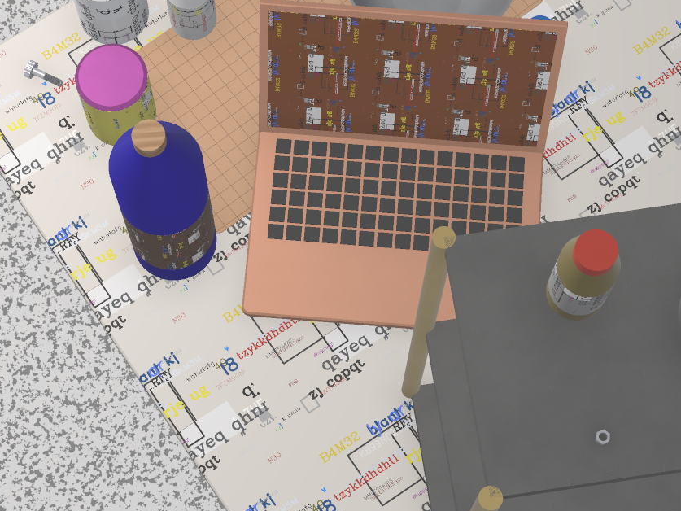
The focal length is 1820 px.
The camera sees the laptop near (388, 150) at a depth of 1.9 m.
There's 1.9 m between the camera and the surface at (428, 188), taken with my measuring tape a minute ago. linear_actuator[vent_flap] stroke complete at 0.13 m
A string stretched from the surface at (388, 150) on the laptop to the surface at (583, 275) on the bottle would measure 0.7 m.
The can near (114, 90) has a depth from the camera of 1.8 m.
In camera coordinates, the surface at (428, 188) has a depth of 1.9 m.
